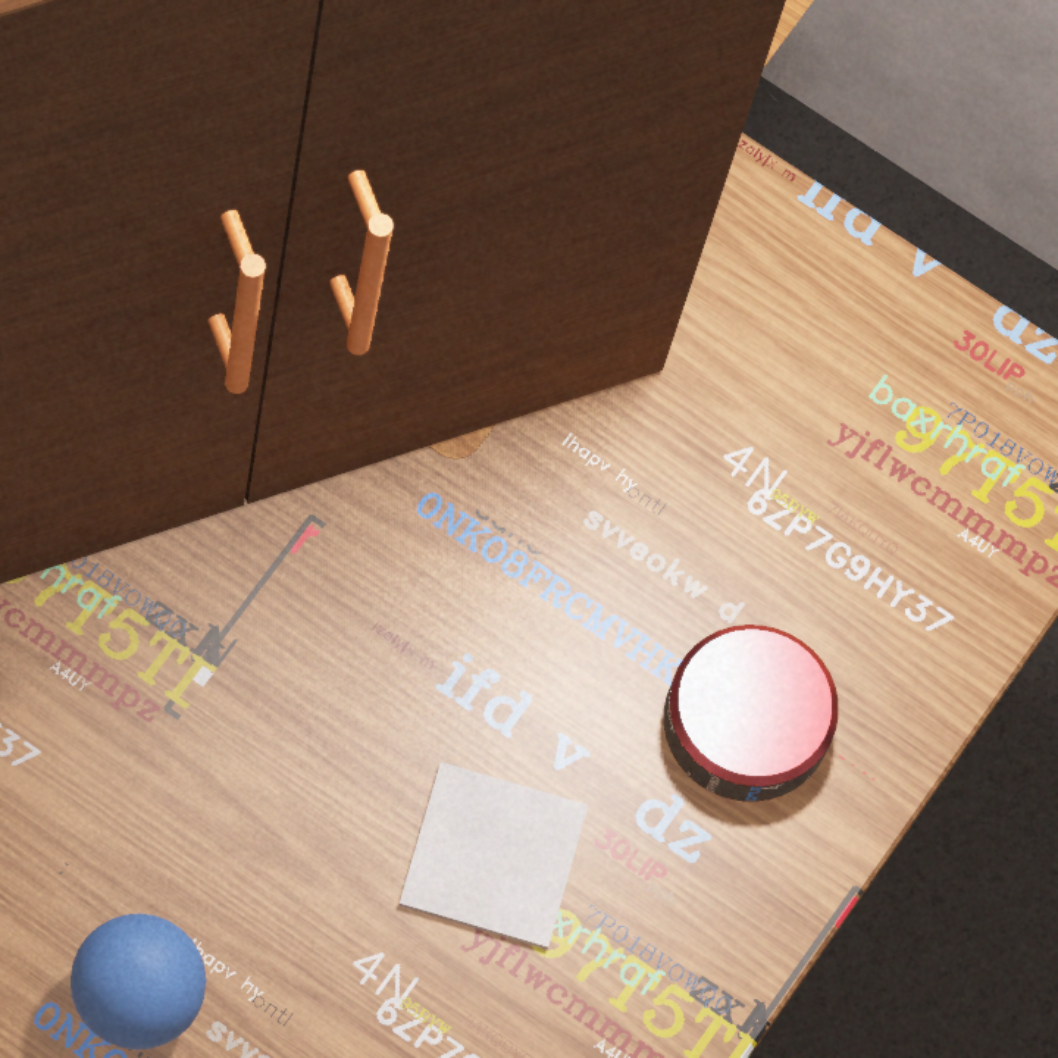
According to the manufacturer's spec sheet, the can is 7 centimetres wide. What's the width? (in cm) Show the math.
Real size ≈ 7.0 cm (as stated)
There's nothing to calculate: the width is 7.0 cm.
